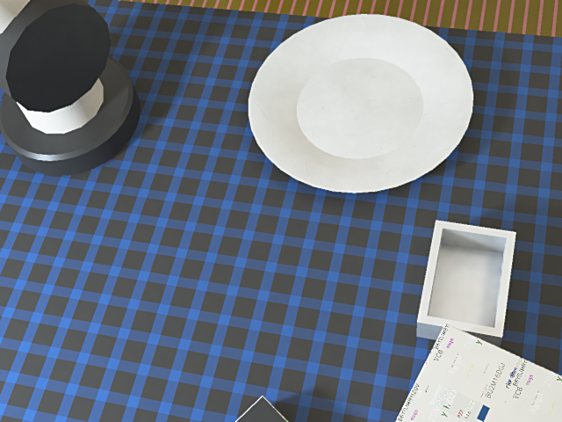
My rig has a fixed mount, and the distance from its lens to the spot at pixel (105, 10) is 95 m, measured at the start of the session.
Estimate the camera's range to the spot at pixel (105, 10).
Roughly 95.1 cm. The 95 m figure must have the wrong number or unit.
